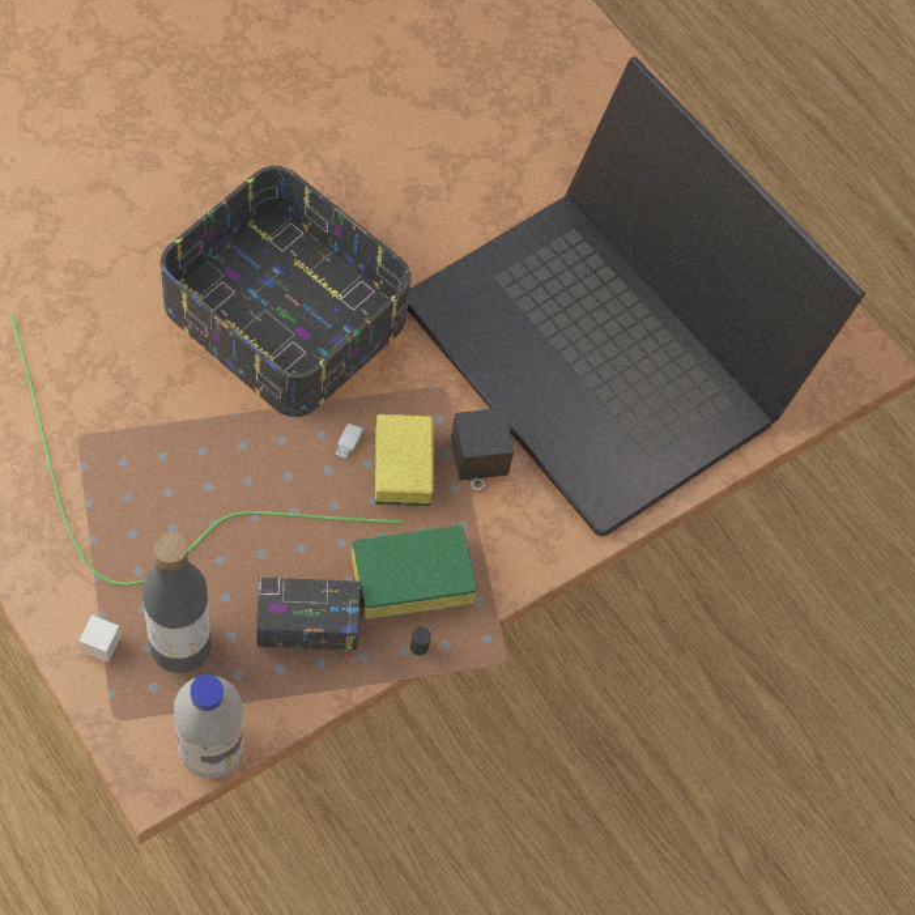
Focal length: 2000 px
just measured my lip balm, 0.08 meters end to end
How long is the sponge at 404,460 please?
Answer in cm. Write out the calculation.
Distance from the camera ≈ 202.7 cm
Edge pixels: (403, 416), (403, 505)
Size in pixels = 505 − 416 = 89 px
True size = distance from the camera × size in pixels ÷ focal length = 202.7 × 89 ÷ 2000 = 9.0 cm
